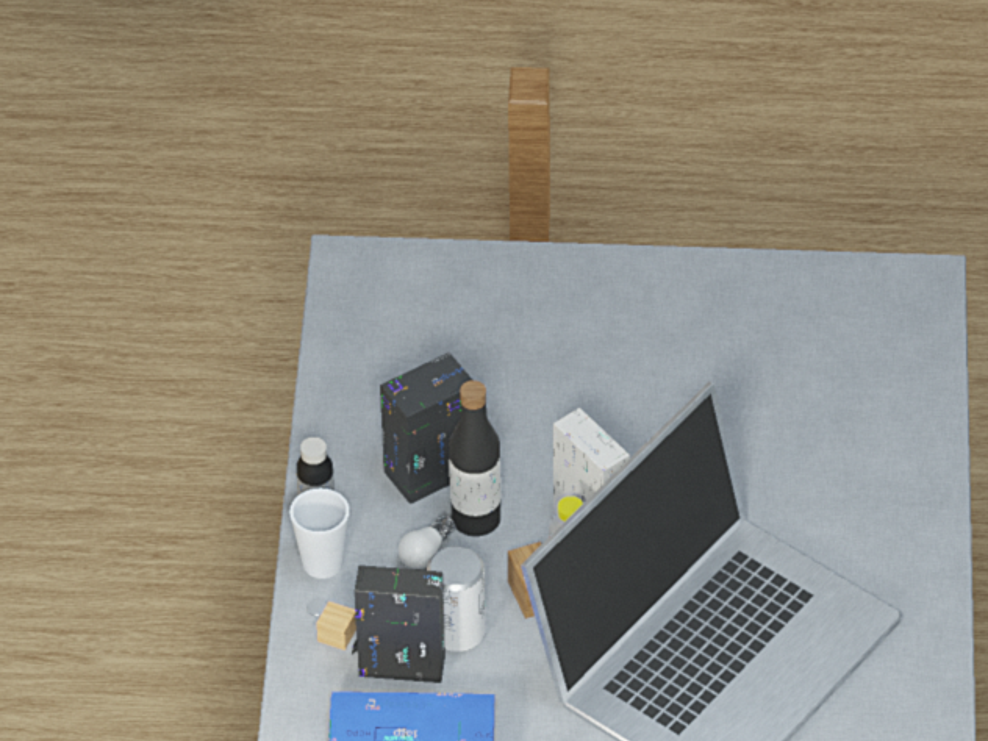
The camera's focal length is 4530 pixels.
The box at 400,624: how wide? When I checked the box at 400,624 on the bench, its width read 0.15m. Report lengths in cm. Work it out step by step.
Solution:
Actual size ~ 15.0 cm (as stated)
Answer: 15.0 cm
